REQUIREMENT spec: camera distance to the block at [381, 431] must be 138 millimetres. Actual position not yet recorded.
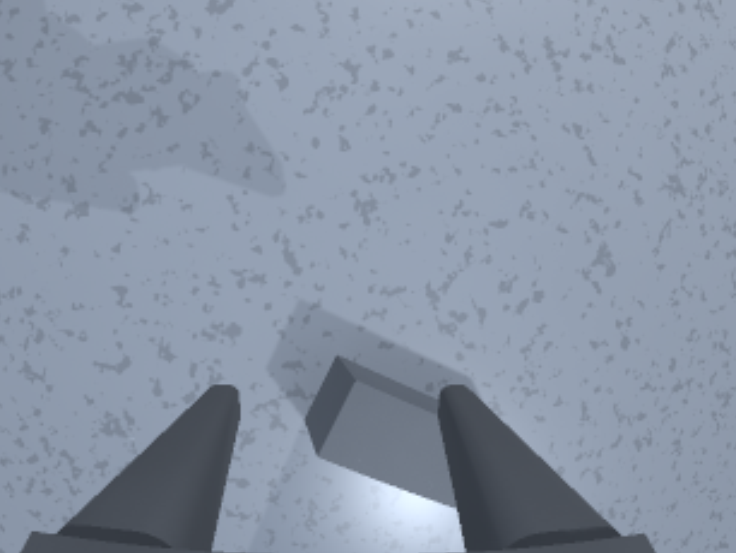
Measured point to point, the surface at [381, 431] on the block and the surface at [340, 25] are 142 millimetres apart.
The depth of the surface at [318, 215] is 215 millimetres.
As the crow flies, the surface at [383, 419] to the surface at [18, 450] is 137 millimetres.
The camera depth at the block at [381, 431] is 187 millimetres.
